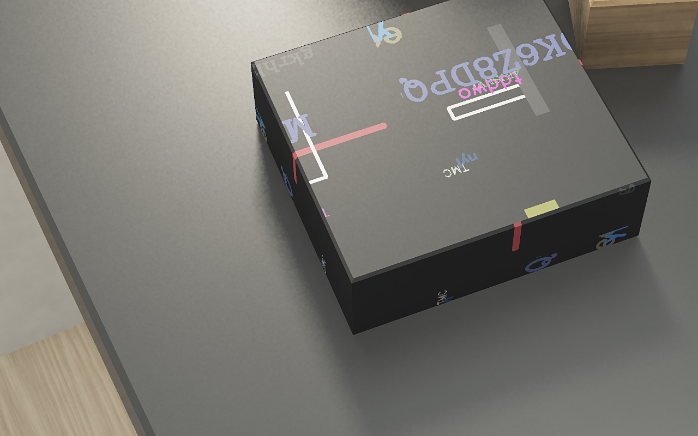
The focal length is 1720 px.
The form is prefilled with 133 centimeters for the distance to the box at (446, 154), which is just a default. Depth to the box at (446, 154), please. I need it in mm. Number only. 456
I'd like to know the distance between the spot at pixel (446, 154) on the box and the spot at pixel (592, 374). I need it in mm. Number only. 69
